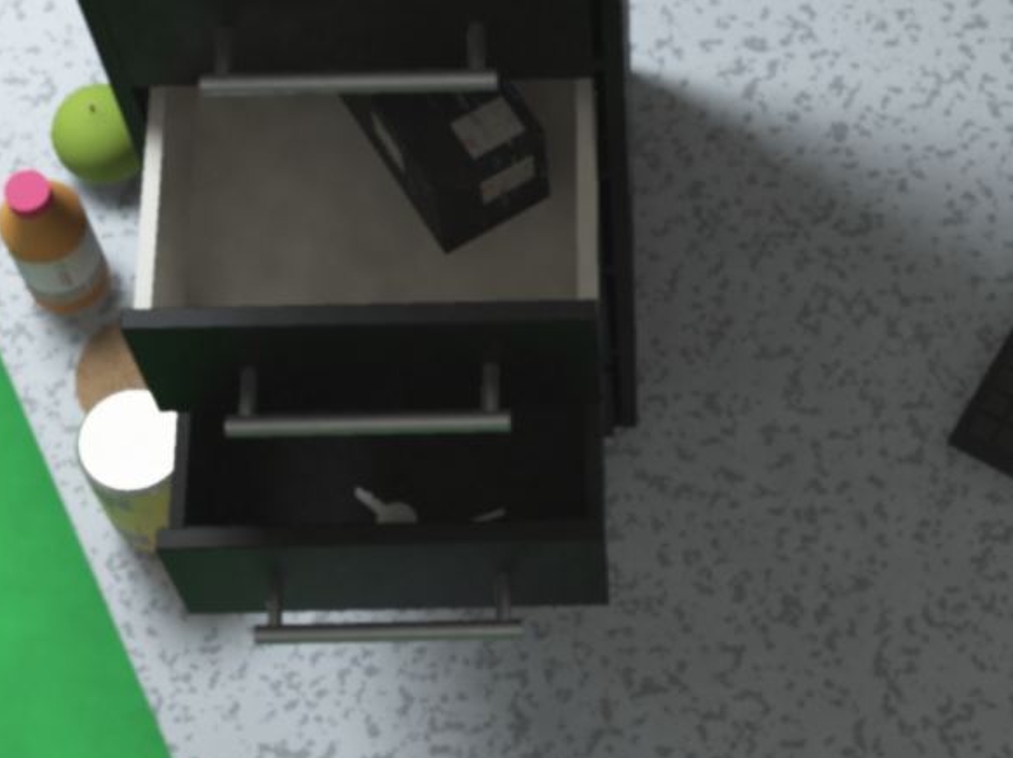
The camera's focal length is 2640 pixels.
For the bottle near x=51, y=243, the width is 0.05 meters.
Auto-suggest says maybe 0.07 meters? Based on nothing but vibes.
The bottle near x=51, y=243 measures 0.05 meters across.
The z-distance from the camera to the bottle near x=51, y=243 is 1.74 meters.
